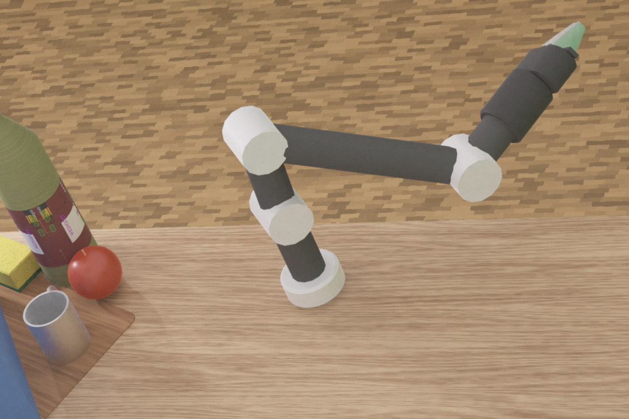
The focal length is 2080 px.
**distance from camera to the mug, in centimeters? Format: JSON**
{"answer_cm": 284}

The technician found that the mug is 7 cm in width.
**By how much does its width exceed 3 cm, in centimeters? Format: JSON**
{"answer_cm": 4}

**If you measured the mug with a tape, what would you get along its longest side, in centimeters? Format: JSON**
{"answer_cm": 11}

